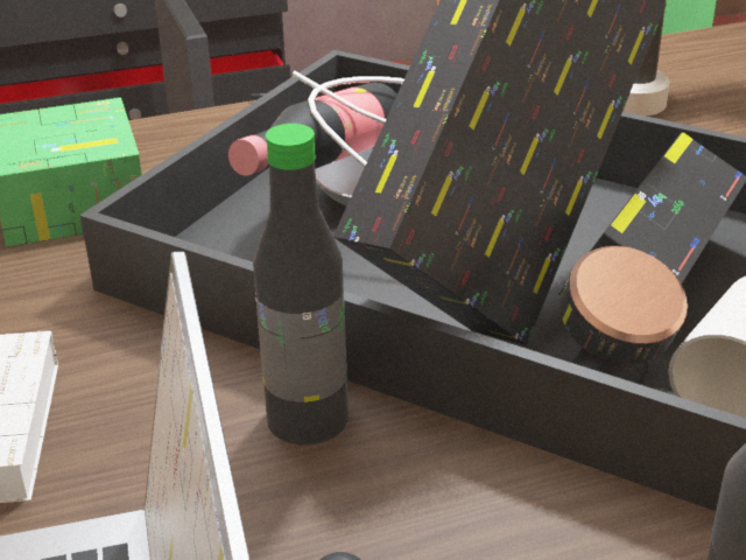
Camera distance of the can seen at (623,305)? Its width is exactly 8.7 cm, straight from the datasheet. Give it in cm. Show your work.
True size = 8.7 cm (as stated)
Endpoints: (569, 278), (676, 332)
Size in the image = sqrt((676 - 569)**2 + (332 - 278)**2) = 120 px
Focal length ~ 1140 px
Distance from the camera = focal length * true size / size in the image = 1140 * 8.7 / 120 = 82.7 cm
